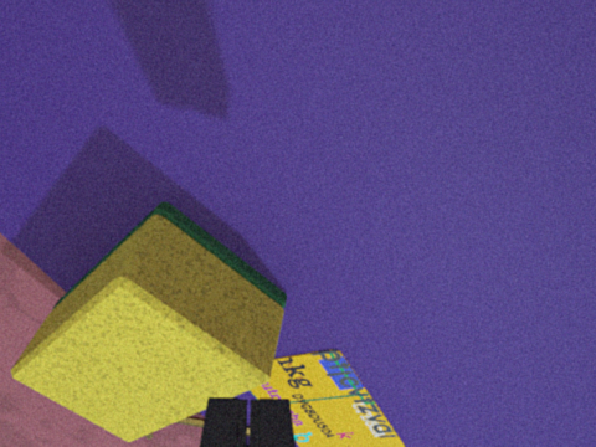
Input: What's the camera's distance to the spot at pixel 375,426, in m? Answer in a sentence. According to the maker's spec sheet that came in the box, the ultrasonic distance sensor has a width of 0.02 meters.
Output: The z-distance from the camera to the spot at pixel 375,426 is 0.226 meters.
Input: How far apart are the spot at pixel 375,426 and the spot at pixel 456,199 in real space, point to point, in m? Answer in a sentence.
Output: Measured point to point, the spot at pixel 375,426 and the spot at pixel 456,199 are 0.133 meters apart.
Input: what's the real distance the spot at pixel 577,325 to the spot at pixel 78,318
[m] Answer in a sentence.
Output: Between the spot at pixel 577,325 and the spot at pixel 78,318, the distance is 0.162 meters.
